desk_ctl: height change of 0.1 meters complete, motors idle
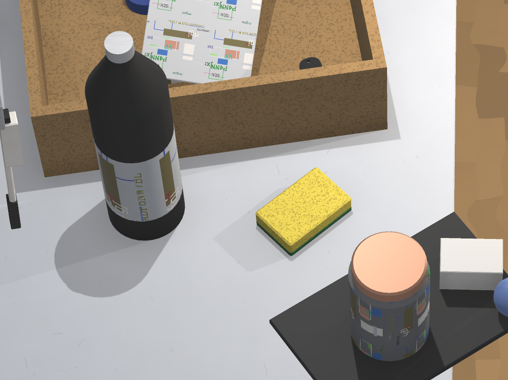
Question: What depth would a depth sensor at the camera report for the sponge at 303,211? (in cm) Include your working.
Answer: Real size ≈ 6.5 cm
Opposite edges: (286, 189), (321, 233)
Apparent size = √((321 − 286)² + (233 − 189)²) = 56 px
Focal length ≈ 2300 px
Distance = focal length × real size / apparent size = 2300 × 6.5 / 56 = 267.0 cm
